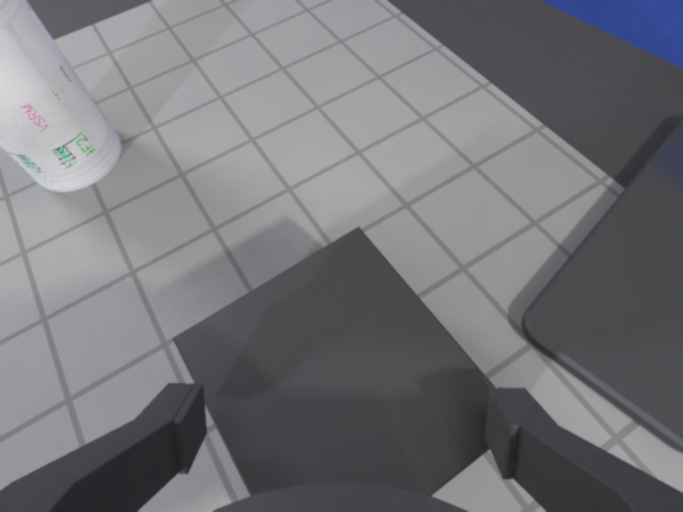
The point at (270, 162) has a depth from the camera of 24 centimeters.
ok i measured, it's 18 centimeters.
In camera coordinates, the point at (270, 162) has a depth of 18 centimeters.
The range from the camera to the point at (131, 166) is 18.4 centimeters.
